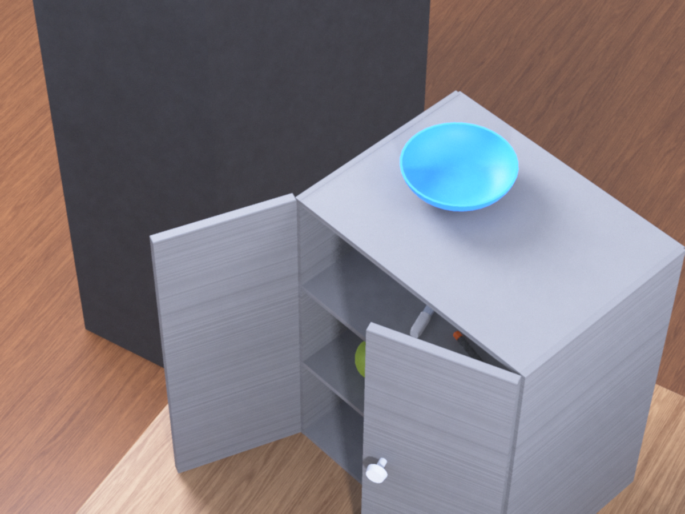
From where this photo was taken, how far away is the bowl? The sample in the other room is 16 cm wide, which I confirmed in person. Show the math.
True size ≈ 15.0 cm
Endpoints: (400, 166), (518, 166)
Size in pixels = 518 − 400 = 118 px
Focal length ≈ 1750 px
Depth = focal length × true size ÷ size in pixels = 1750 × 15.0 ÷ 118 = 222.5 cm
